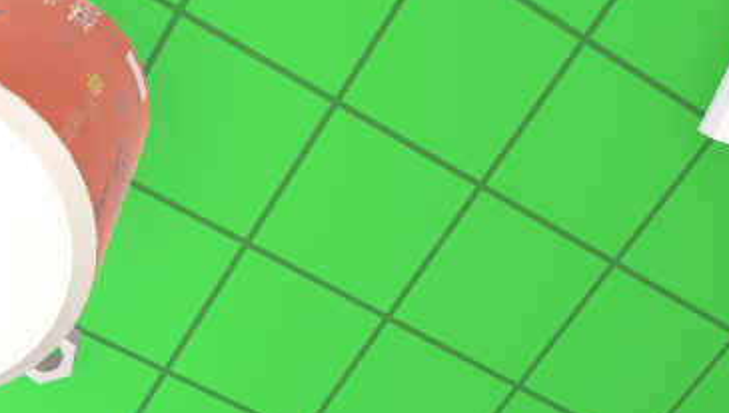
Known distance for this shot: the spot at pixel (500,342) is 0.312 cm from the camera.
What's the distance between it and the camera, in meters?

Roughly 0.312 metres. The 0.312 cm figure must have the wrong number or unit.

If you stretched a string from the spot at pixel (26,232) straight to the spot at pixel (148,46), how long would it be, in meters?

0.112 metres

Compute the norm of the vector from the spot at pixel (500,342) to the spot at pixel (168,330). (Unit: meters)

0.116 metres

